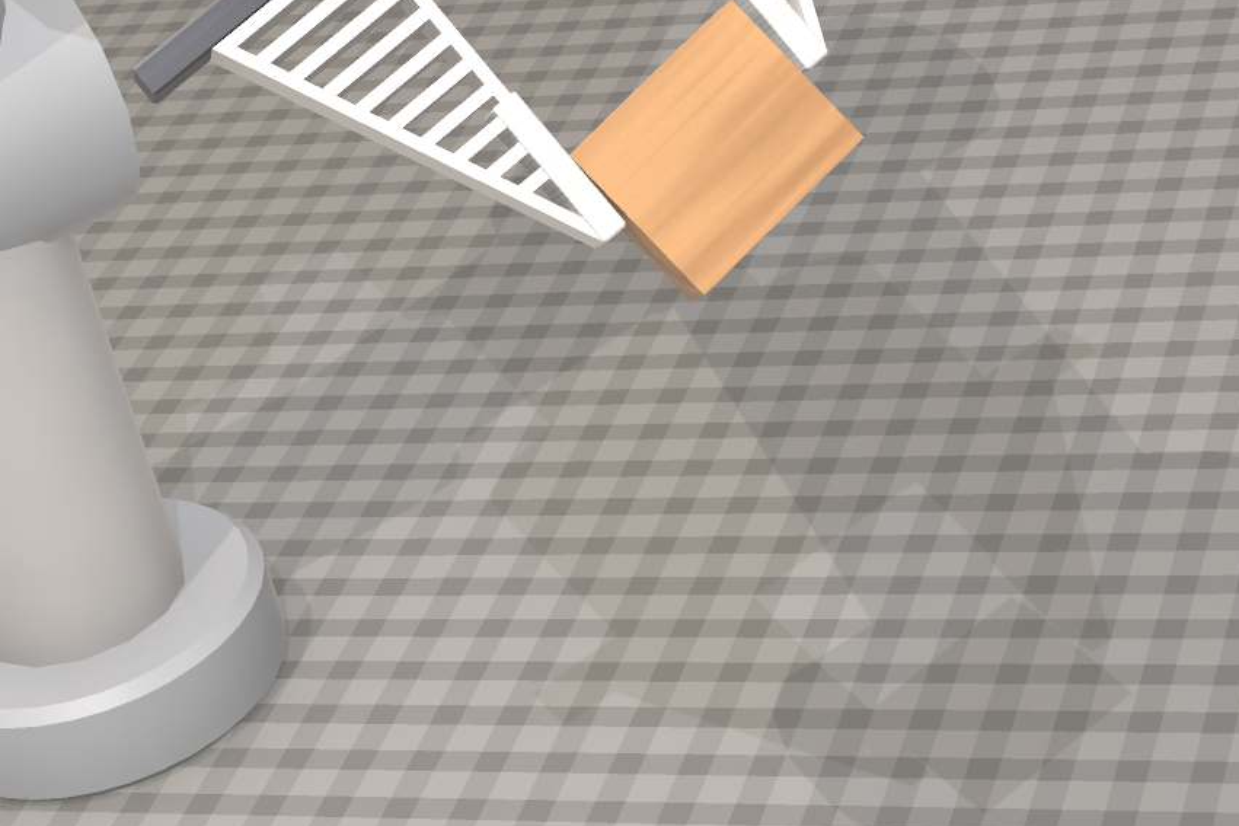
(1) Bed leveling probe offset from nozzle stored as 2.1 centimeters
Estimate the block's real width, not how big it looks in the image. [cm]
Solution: ~4.1 centimeters
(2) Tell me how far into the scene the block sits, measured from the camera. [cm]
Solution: ~61 centimeters
